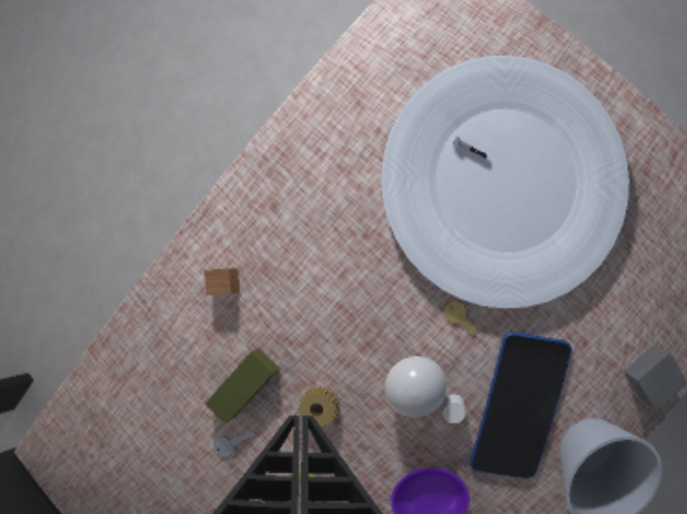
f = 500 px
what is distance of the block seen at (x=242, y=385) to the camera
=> 472 mm.
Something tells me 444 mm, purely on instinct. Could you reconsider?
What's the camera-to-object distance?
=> 472 mm.
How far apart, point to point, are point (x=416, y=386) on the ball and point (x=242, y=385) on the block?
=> 172 mm.
